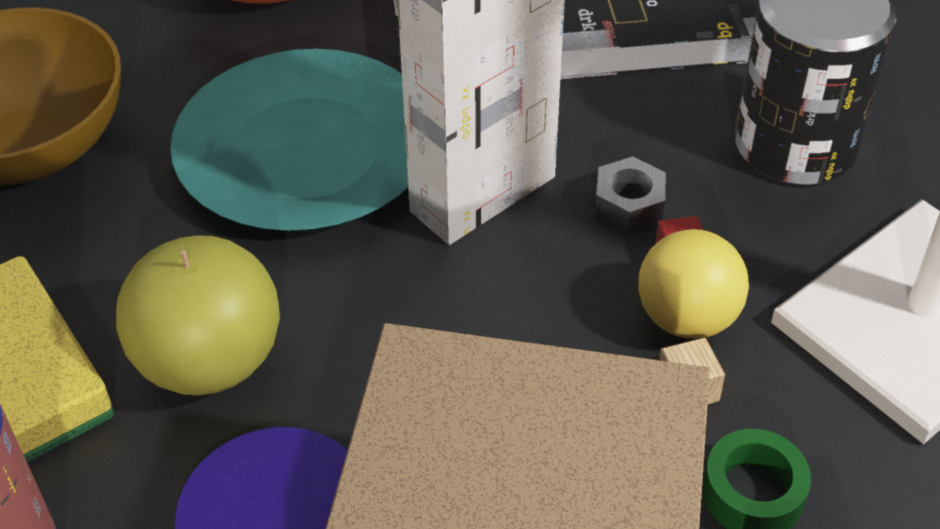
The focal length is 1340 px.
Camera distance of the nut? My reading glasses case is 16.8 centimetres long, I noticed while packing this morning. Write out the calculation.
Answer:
Real size ≈ 3.8 cm
Endpoints: (597, 194), (664, 199)
Size in the image = √((664 - 597)² + (199 - 194)²) = 67 px
Distance from the camera = focal length × real size / size in the image = 1340 × 3.8 / 67 = 76.0 cm
